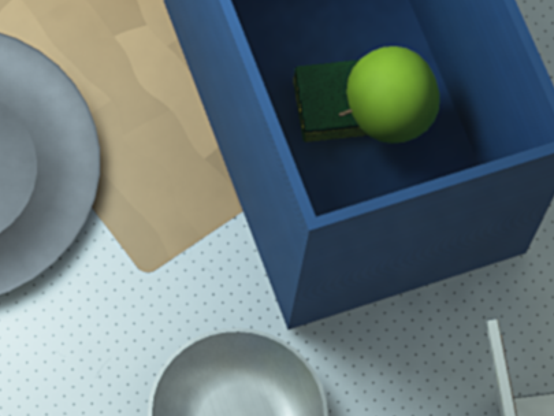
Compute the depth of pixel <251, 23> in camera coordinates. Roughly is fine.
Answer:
1.7 m
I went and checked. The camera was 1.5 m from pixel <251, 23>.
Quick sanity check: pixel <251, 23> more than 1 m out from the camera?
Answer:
yep
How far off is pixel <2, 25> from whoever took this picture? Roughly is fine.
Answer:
1.5 m
